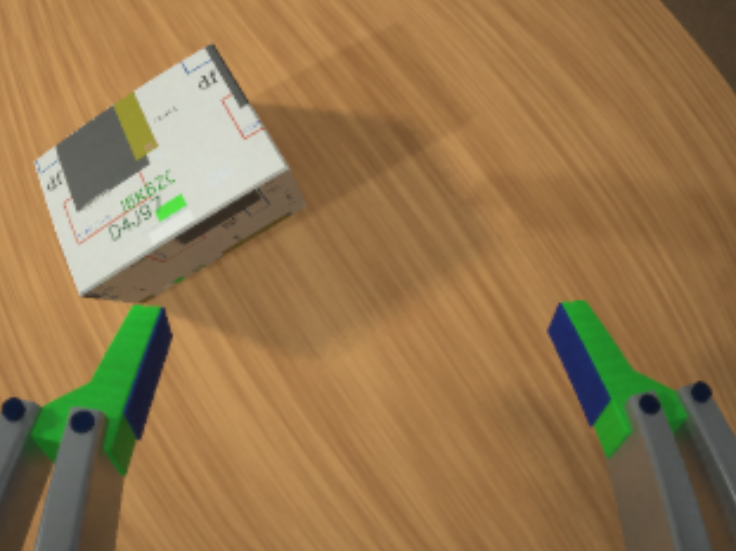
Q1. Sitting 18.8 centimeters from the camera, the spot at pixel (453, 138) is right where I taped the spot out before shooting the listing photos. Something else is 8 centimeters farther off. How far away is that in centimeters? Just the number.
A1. 26.8

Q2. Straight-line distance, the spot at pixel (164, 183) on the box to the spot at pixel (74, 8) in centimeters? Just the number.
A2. 17.3

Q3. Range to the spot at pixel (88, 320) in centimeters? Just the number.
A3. 17.7

